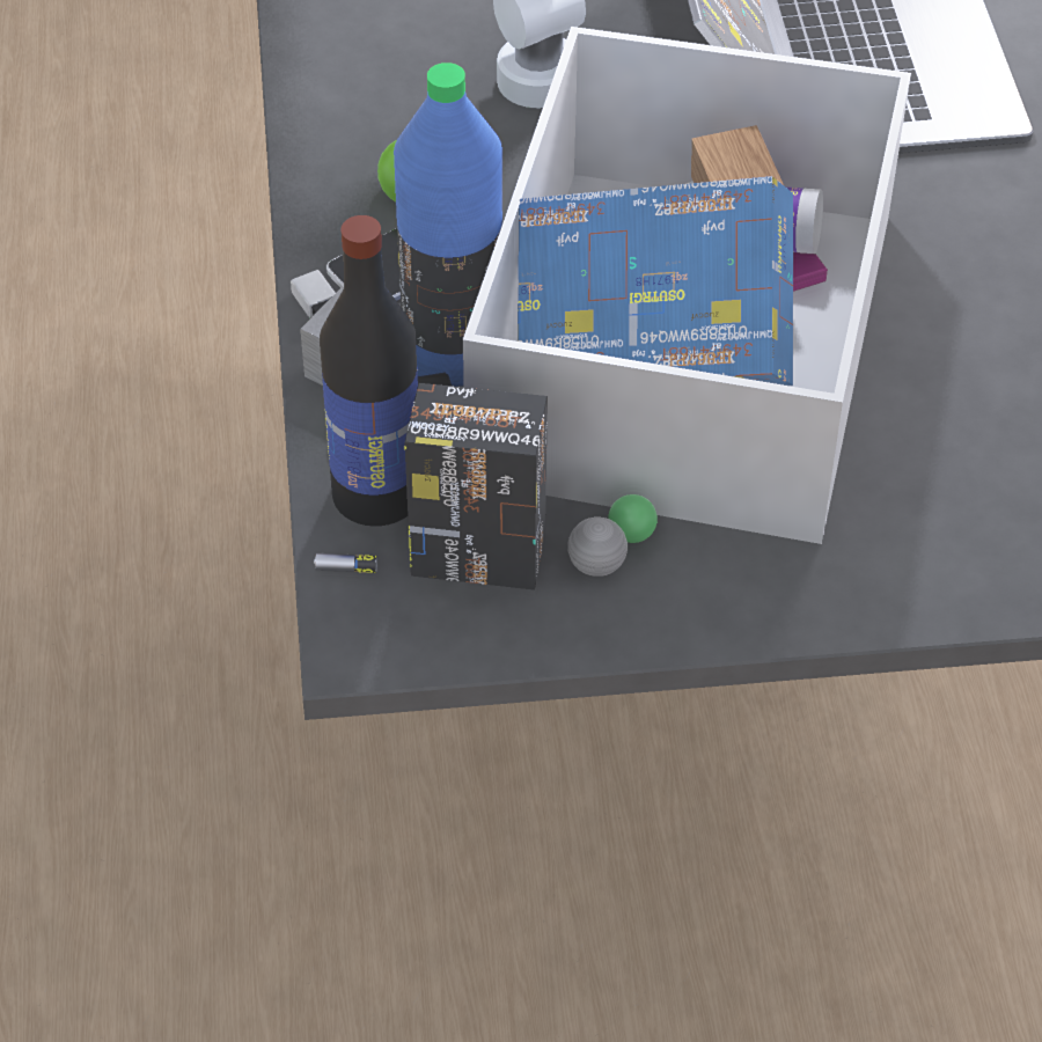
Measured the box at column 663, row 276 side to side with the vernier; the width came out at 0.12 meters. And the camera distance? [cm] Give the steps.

Physical size ~ 12.0 cm (as stated)
Edges: (655, 186), (655, 364)
Size in the image = 364 - 186 = 178 px
Focal length ~ 2500 px
Depth = focal length * physical size / size in the image = 2500 * 12.0 / 178 = 168.5 cm
